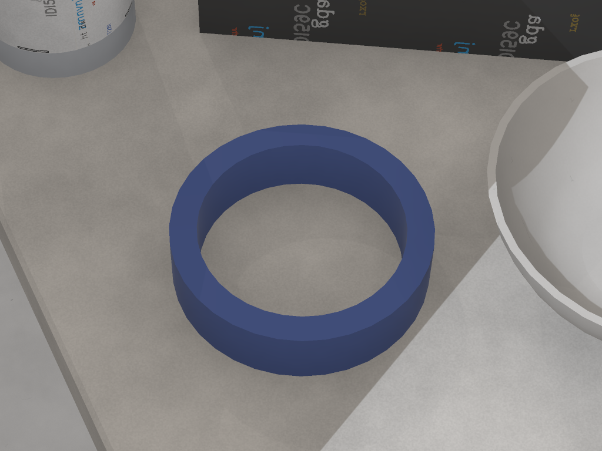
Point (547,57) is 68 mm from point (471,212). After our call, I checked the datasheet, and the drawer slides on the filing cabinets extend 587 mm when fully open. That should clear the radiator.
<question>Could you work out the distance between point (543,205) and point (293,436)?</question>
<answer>105 mm</answer>
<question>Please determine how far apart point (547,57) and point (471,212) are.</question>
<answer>68 mm</answer>
